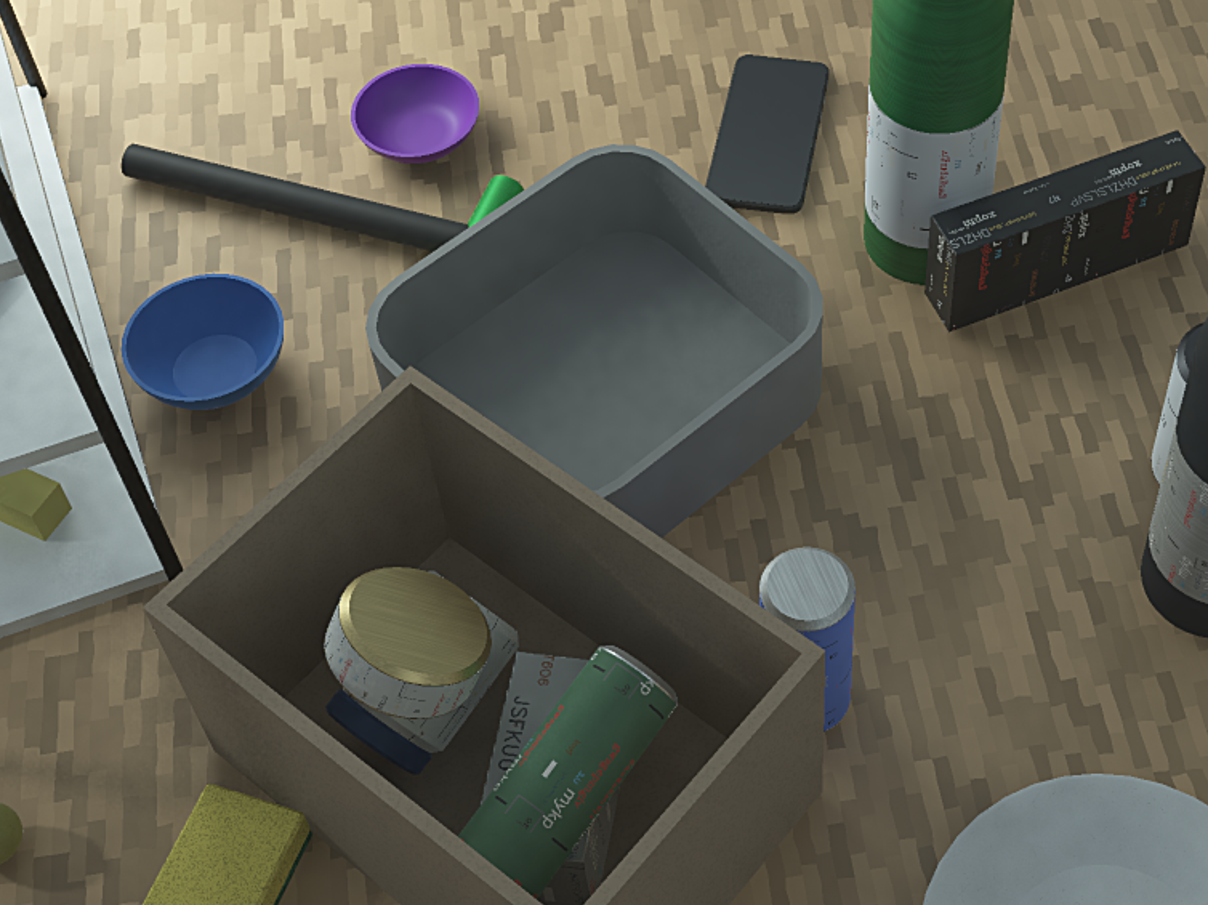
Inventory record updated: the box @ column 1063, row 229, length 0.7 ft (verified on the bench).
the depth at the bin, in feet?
The depth is 5 ft.
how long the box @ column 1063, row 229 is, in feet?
0.7 ft.
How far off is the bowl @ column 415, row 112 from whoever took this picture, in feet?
Depth: 5.4 ft.
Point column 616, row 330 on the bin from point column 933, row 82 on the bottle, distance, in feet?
It comes to 1 ft.
